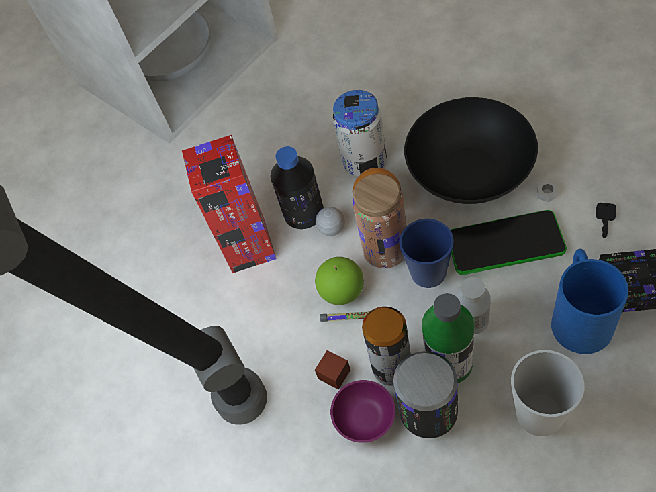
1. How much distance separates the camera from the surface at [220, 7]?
approximately 143.9 centimeters
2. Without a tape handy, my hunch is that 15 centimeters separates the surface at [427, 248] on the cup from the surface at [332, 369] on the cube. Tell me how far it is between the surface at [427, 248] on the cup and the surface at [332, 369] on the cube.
approximately 22.1 centimeters
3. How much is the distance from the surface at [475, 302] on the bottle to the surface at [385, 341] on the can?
approximately 14.3 centimeters
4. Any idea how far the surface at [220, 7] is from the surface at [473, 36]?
approximately 45.4 centimeters
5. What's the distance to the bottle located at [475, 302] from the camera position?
approximately 100.8 centimeters
